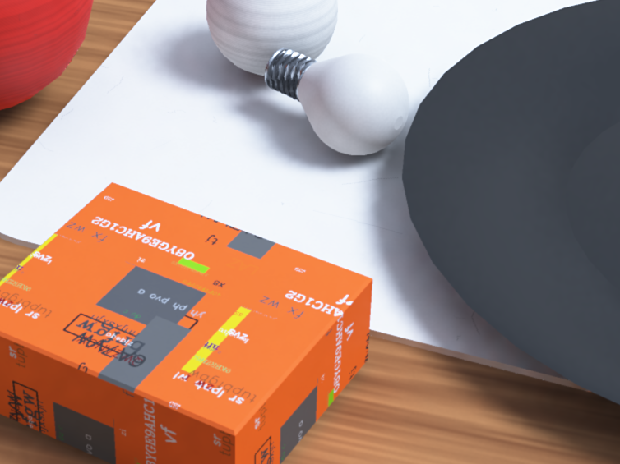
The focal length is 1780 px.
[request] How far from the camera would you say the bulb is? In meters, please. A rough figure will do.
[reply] roughly 0.53 m
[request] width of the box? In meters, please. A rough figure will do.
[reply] roughly 0.09 m
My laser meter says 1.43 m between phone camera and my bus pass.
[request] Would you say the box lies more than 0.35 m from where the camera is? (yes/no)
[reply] yes
